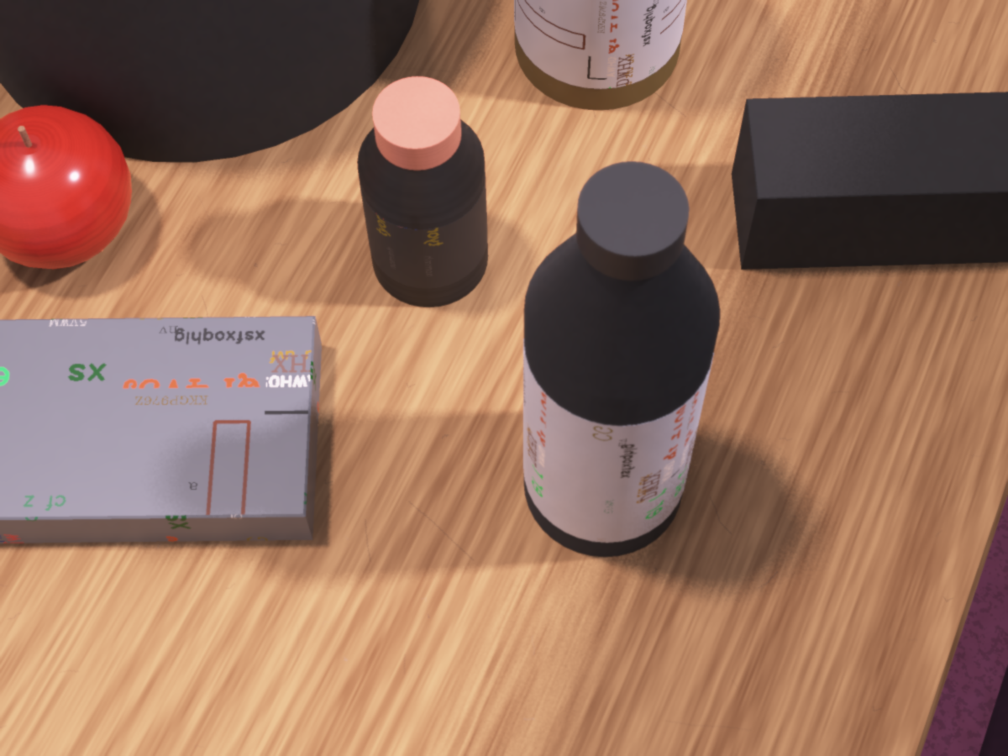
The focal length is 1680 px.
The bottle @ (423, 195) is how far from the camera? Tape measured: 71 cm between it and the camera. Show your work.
Distance = 71.0 cm (from the question)
No estimate is needed, so the answer is 71.0 cm.
